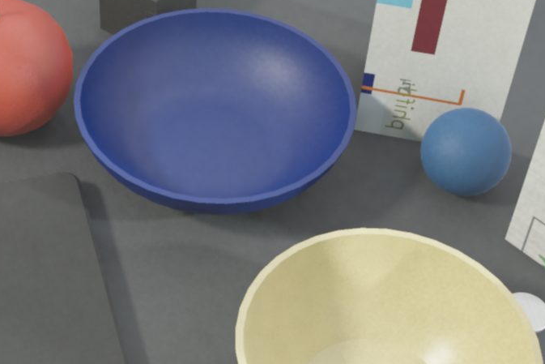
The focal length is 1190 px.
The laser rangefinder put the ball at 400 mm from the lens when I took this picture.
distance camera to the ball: 400 mm
